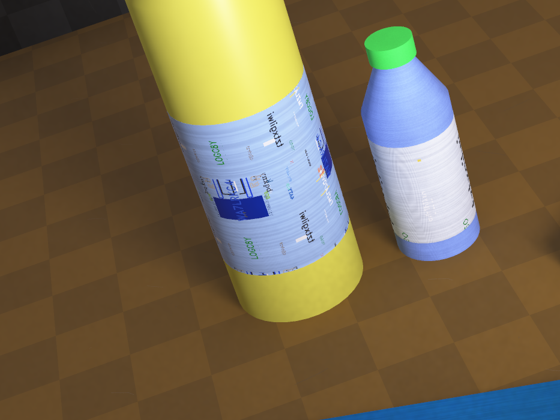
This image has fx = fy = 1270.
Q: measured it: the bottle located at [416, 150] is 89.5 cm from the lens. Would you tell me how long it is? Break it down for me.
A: Distance from the camera ~ 89.5 cm (as stated)
Edges: (386, 27), (442, 258)
Apparent span = sqrt((442 - 386)**2 + (258 - 27)**2) = 238 px
Real span = distance from the camera * apparent span / focal length = 89.5 * 238 / 1270 = 16.8 cm
